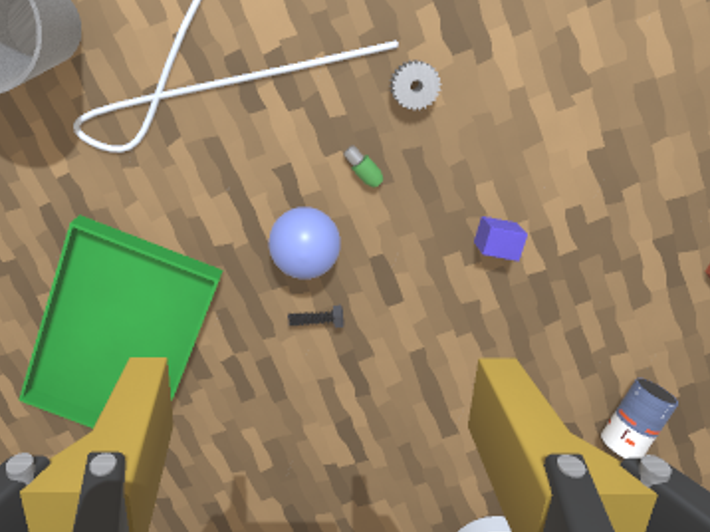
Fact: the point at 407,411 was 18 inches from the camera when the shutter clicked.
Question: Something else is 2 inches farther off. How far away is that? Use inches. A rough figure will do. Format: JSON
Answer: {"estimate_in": 20}

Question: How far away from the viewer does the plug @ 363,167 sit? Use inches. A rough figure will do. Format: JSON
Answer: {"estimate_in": 14}

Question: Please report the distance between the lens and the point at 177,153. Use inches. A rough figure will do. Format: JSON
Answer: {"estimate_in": 14}

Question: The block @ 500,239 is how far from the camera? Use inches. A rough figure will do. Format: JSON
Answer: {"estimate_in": 15}

